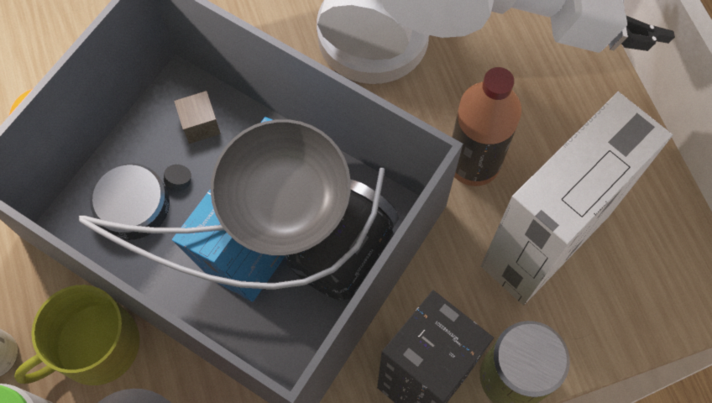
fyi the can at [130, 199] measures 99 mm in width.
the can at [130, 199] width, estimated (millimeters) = 99
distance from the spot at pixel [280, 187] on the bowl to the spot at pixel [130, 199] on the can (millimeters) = 223
